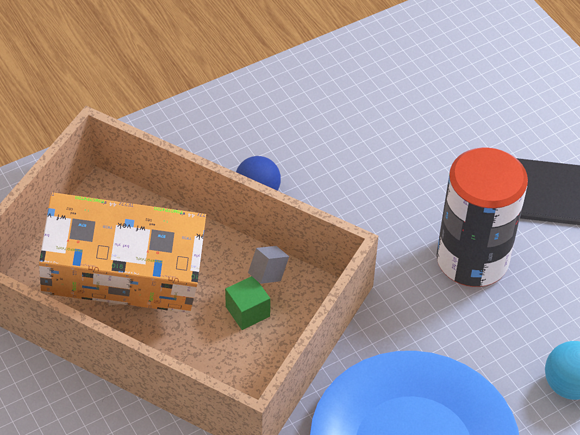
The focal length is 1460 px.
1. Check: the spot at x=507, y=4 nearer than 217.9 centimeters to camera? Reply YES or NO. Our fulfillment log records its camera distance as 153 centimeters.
YES.
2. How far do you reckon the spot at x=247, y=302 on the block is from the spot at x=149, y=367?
11.7 centimeters.
